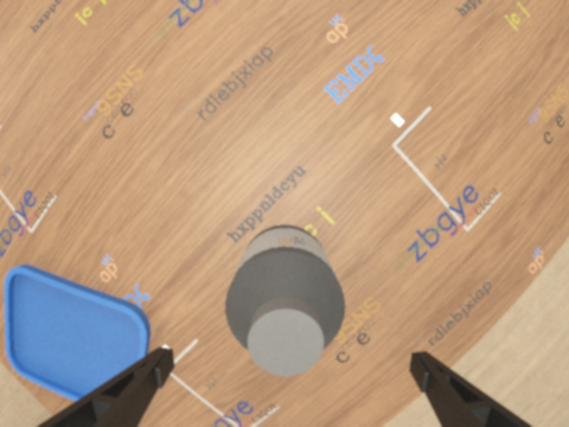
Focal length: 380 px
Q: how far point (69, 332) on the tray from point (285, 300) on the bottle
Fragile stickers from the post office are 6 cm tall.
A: 21.9 cm
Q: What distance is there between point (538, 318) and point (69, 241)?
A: 157 cm
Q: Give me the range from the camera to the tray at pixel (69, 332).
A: 26.3 cm
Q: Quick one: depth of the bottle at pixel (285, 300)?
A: 14.8 cm
